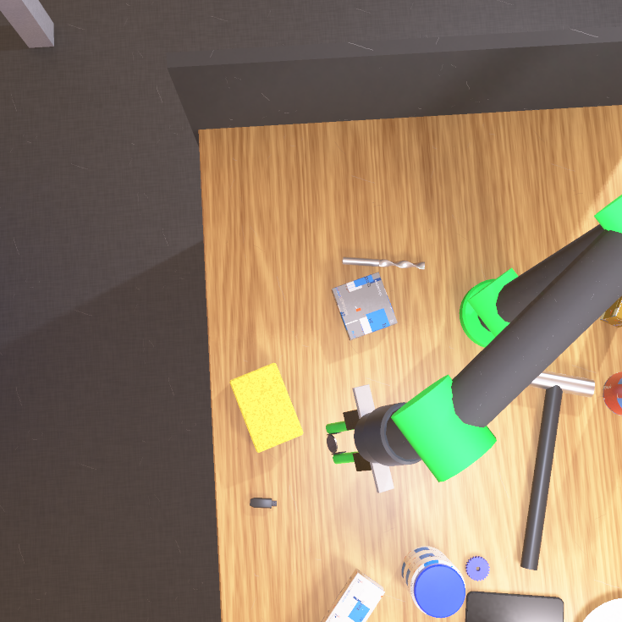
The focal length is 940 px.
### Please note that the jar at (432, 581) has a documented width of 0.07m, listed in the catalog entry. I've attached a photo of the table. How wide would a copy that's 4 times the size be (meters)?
Going by the figure you gave, it's 0.28m.

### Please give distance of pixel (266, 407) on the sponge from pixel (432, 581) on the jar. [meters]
It comes to 0.34m.

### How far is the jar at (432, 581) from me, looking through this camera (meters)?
It's 1.25m away.

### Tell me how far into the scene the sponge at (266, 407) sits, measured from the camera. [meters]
The depth is 1.39m.

